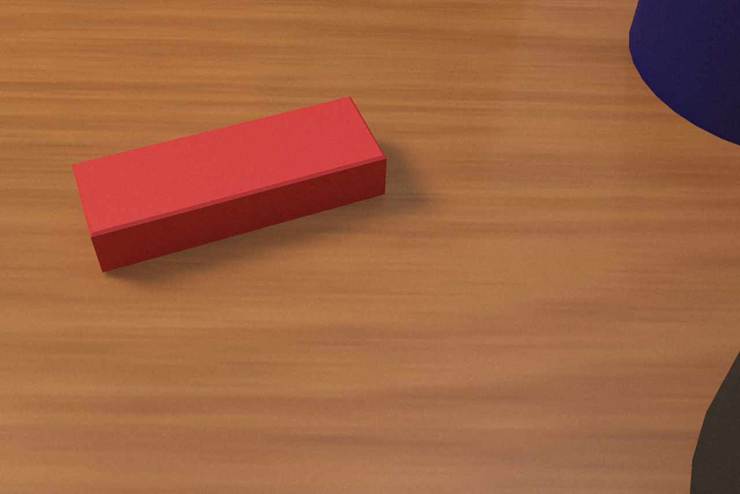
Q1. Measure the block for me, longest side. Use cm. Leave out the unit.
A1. 8.3

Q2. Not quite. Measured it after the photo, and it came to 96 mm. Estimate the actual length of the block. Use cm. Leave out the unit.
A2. 9.6

